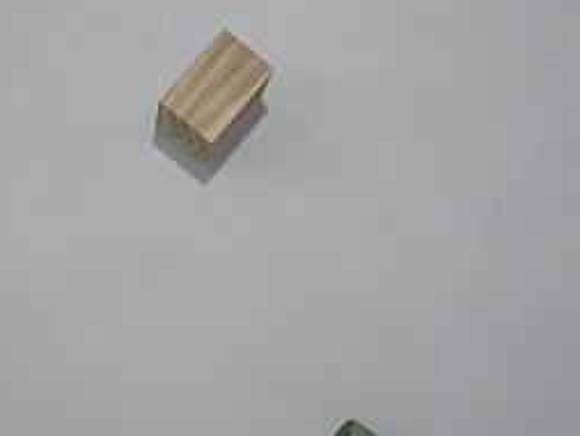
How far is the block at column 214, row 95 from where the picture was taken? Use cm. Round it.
Roughly 45 cm

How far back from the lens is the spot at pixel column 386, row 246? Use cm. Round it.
Roughly 51 cm

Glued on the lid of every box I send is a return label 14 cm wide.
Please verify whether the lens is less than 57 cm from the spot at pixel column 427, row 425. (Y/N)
Y

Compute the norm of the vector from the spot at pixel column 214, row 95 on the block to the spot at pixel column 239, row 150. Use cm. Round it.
Roughly 6 cm

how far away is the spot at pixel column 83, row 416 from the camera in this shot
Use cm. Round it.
Roughly 45 cm

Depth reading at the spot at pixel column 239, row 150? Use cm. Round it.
Roughly 50 cm

